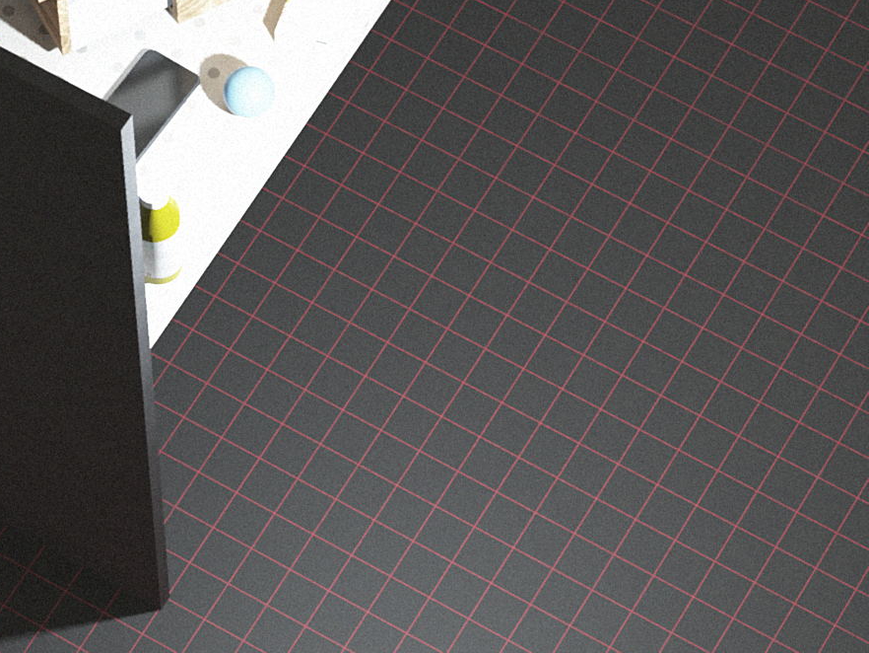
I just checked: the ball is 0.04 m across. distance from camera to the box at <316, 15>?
roughly 3.31 m

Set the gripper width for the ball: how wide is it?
0.04 m

